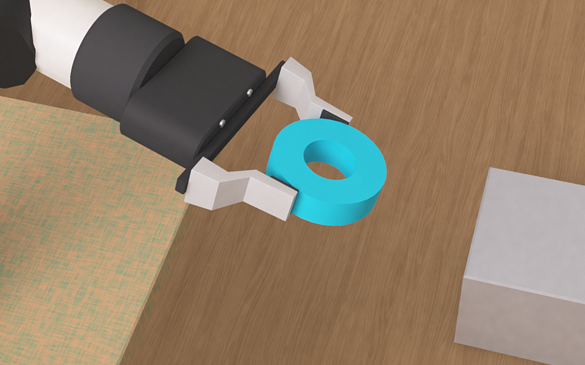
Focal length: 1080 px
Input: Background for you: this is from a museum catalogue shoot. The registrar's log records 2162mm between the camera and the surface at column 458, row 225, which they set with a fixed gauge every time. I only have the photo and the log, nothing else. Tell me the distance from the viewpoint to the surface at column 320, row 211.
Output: about 610mm
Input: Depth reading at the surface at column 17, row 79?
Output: about 664mm
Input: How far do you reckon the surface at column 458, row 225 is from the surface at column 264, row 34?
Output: about 683mm
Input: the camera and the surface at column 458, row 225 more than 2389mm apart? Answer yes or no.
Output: no
